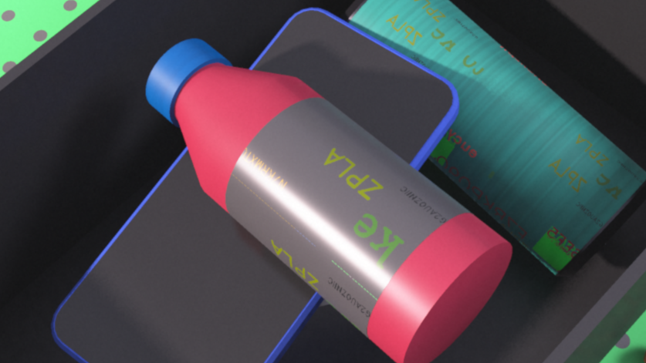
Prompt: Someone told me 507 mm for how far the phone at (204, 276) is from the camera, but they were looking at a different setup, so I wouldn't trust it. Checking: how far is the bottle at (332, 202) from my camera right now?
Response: 317 mm

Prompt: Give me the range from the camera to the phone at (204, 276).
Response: 372 mm

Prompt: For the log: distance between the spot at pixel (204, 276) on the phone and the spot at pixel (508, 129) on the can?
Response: 124 mm

